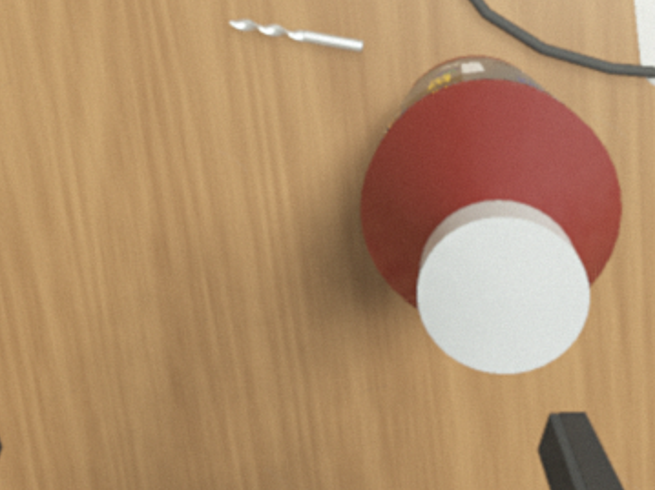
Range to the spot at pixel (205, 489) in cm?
41.8 cm
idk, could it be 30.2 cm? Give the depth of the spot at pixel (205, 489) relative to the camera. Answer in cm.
41.8 cm
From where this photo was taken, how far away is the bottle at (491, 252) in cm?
14.3 cm
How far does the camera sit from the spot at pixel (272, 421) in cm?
40.1 cm
